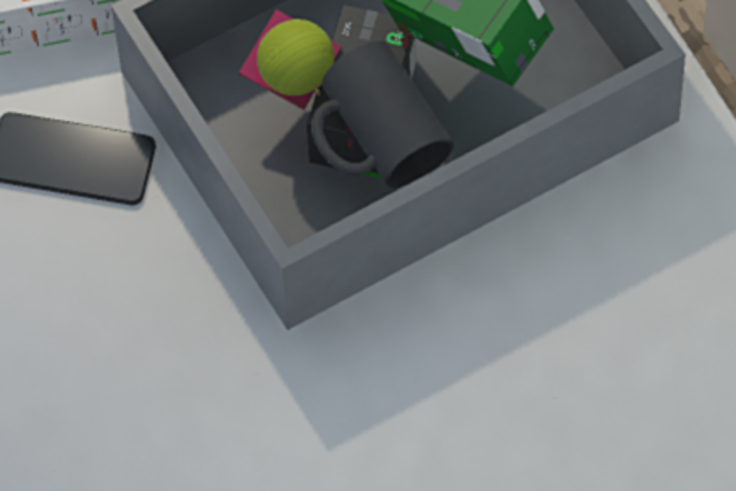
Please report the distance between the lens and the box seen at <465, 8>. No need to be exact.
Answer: 3.4 meters
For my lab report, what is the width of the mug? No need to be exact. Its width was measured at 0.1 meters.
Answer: 0.1 meters
